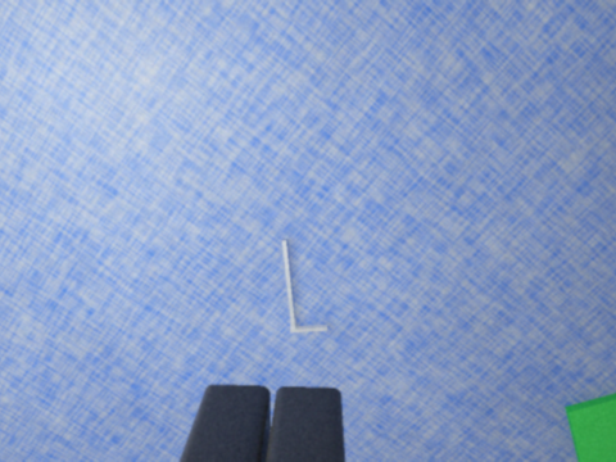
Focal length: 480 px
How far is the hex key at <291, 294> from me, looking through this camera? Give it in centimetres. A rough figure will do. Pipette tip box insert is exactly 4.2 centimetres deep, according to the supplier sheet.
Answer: 26
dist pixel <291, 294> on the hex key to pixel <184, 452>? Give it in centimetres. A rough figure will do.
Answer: 20
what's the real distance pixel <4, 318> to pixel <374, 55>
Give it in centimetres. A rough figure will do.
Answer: 25
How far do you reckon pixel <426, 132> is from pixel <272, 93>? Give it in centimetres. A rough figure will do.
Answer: 8
